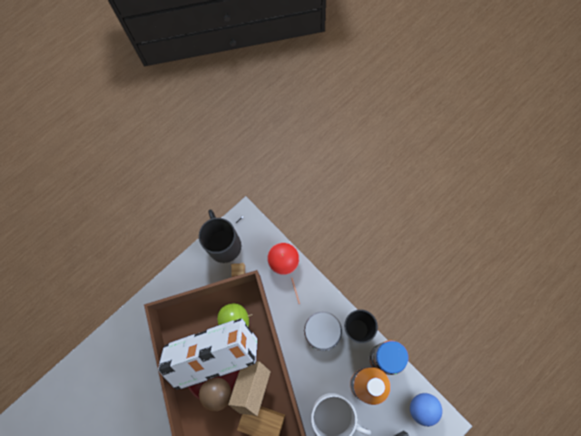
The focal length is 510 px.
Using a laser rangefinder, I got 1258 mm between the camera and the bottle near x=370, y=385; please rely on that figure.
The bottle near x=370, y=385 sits 1258 mm from the camera.
